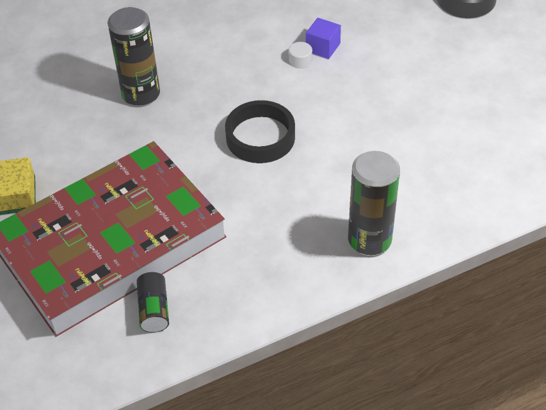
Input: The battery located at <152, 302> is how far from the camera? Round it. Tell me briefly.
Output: It's about 110 cm away.
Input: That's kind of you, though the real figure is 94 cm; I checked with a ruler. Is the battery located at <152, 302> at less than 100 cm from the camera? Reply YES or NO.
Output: YES
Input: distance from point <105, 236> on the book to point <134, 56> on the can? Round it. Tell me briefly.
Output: 22 cm
